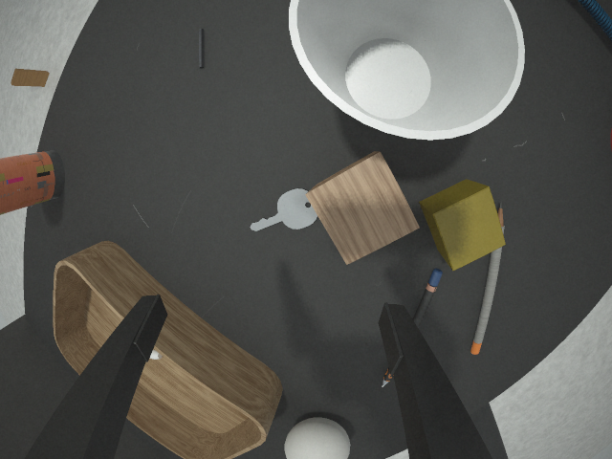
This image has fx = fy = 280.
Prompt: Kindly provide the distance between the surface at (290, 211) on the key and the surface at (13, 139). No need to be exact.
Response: Approximately 267cm

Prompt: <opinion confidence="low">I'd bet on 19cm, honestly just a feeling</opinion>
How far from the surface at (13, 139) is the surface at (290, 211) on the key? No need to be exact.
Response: Approximately 267cm

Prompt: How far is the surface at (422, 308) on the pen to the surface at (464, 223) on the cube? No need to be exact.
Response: Approximately 8cm

